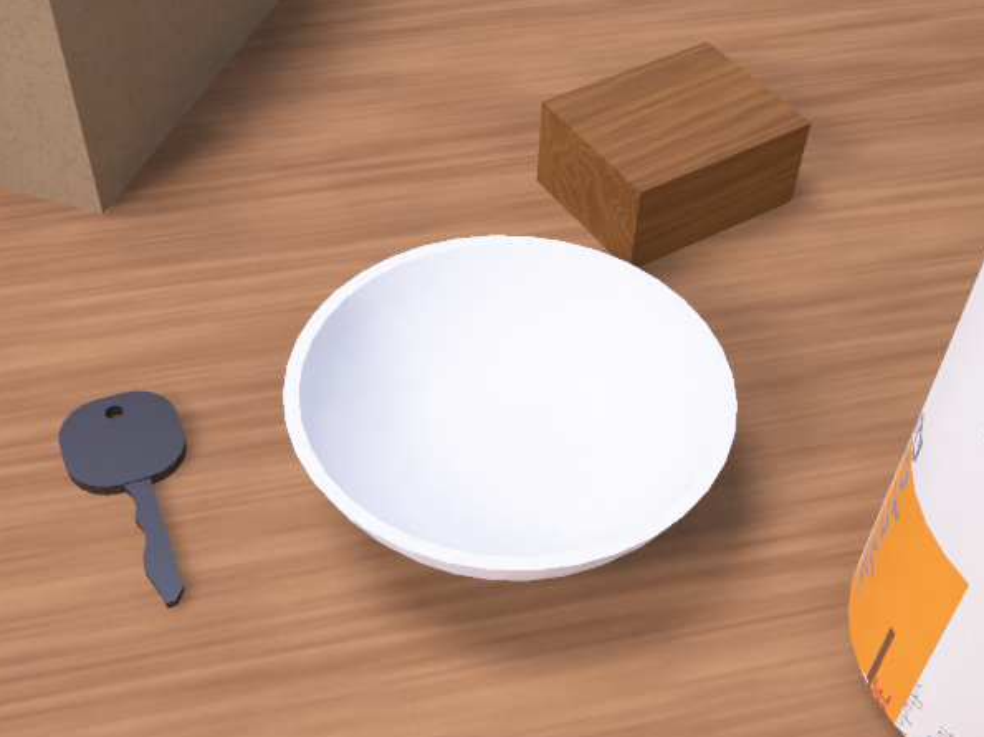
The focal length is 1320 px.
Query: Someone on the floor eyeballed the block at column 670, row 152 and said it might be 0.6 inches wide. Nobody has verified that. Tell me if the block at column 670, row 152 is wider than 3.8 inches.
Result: no
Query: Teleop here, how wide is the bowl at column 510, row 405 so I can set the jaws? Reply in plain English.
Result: 3.5 inches wide.
